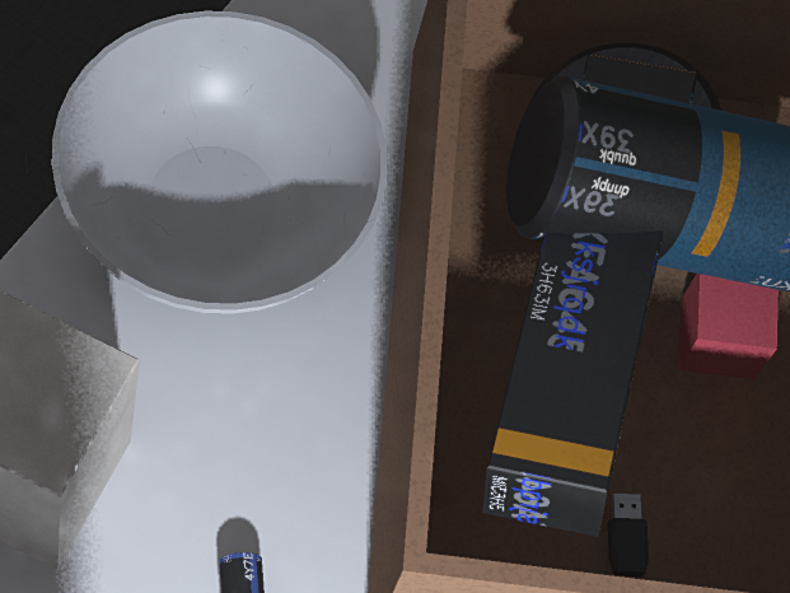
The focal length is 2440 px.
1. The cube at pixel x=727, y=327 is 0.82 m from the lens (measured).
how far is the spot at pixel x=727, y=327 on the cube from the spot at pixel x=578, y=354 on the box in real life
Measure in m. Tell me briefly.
0.114 m
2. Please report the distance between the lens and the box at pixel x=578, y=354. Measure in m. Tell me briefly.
0.729 m.
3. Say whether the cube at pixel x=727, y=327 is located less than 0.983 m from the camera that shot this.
yes
